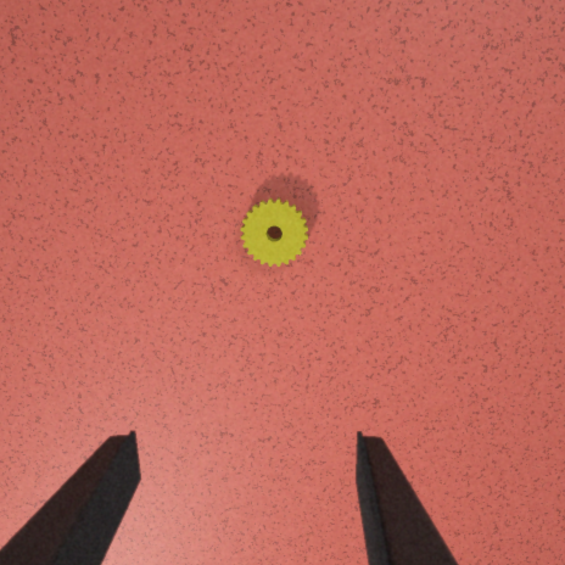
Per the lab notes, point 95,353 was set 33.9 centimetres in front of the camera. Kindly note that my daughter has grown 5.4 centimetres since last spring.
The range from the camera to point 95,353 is 33.9 centimetres.
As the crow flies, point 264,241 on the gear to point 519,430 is 22.4 centimetres.
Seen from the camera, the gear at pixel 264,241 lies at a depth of 30.5 centimetres.
